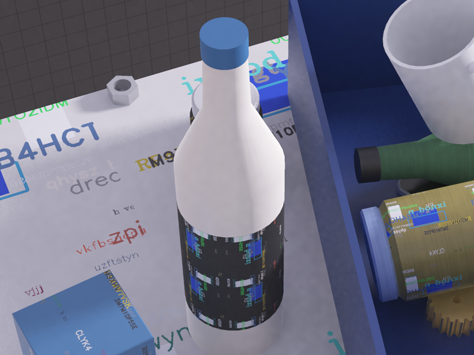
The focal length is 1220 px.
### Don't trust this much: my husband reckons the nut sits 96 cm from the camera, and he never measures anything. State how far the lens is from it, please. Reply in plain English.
Looks like 114.3 cm.

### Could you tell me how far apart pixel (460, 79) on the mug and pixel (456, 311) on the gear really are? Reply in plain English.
18 cm

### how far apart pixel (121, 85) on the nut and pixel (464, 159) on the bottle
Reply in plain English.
That's roughly 33.8 cm.

